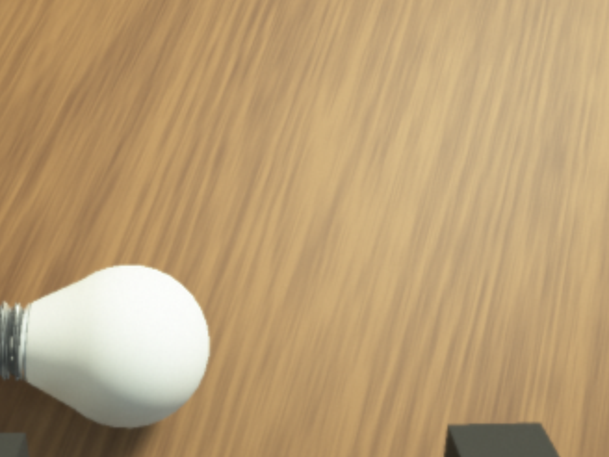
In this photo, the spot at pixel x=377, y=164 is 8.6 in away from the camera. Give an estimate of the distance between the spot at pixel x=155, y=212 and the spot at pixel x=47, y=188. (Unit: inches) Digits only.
1.1
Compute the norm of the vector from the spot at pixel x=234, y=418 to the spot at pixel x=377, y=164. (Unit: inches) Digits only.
3.1
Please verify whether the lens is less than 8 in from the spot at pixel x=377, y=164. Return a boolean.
false
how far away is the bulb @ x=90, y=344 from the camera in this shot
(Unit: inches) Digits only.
5.9
